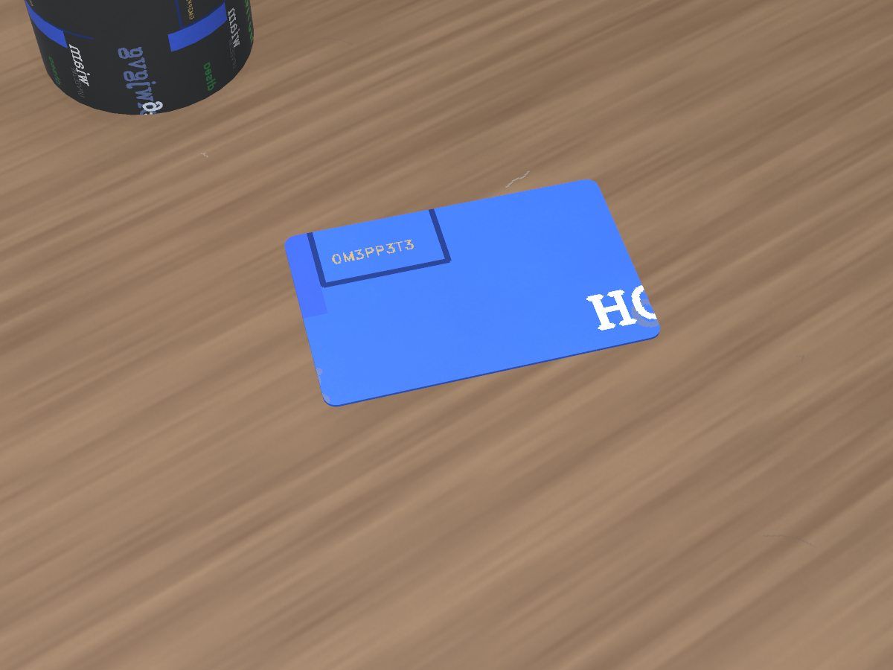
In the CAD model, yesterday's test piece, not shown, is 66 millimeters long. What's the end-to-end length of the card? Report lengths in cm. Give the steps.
Depth ≈ 34.5 cm
Opposite edges: (304, 323), (628, 254)
Span in pixels = √((628 - 304)² + (323 - 254)²) = 331 px
Focal length ≈ 1350 px
Real span = depth × span in pixels / focal length = 34.5 × 331 / 1350 = 8.5 cm
